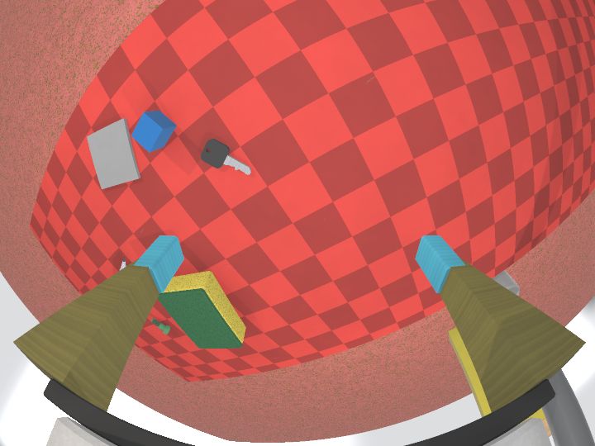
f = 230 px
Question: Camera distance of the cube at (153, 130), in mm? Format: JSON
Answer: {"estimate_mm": 158}

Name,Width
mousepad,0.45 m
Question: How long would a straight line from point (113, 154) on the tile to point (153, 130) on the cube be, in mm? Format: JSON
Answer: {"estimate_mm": 79}

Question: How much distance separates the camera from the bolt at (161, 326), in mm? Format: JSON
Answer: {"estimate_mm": 304}

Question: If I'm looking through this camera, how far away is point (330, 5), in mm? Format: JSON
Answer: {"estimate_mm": 131}

